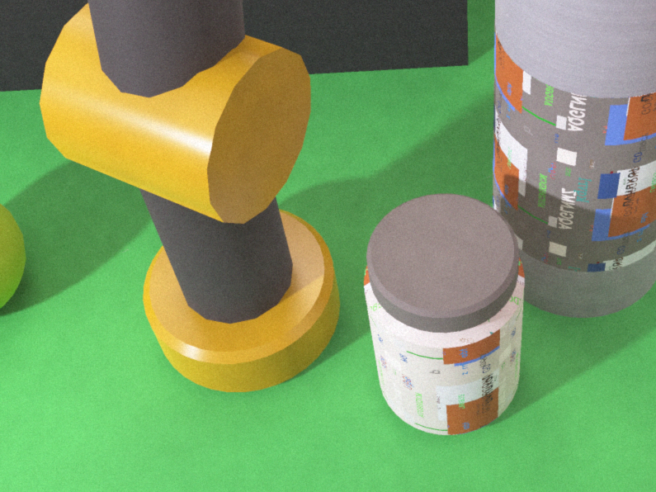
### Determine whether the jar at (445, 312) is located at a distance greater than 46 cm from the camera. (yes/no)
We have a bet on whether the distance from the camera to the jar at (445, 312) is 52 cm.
no

